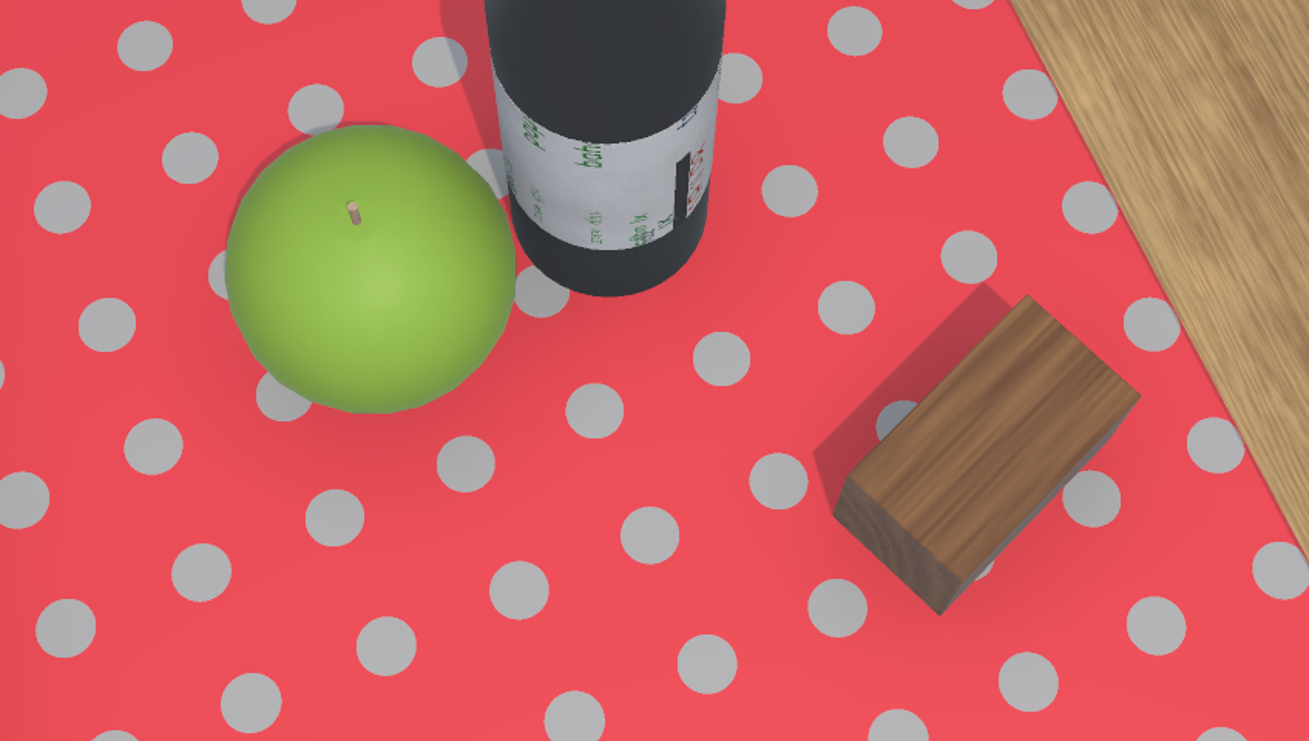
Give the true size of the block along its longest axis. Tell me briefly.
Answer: The longest visible dimension of the block is 8.3 cm.
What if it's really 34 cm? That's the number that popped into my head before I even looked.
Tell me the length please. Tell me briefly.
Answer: The true length of the block, not its pixel size, is 8.3 cm.
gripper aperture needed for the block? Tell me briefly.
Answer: The block measures 4.4 cm across.
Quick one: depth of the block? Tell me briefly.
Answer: Along the camera's viewing axis, the block is 61.4 cm out.
